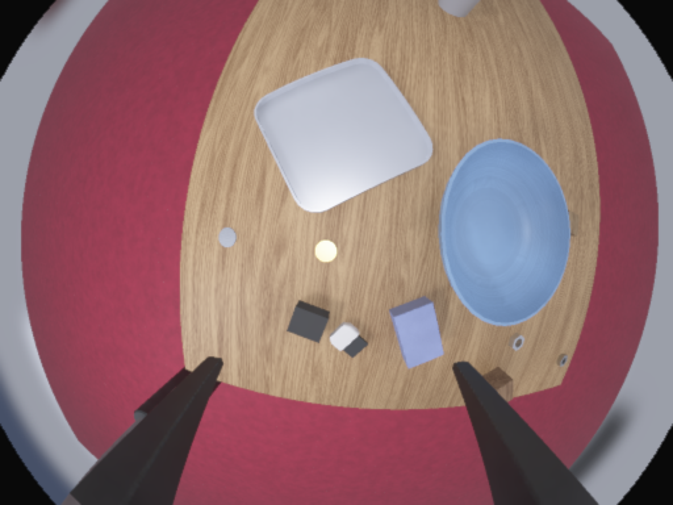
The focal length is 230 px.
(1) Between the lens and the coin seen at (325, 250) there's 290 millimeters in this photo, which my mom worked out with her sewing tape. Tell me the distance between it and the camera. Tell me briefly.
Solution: 290 millimeters, going by the figure you gave.
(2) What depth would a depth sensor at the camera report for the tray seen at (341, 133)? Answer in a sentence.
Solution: It's 277 millimeters away.
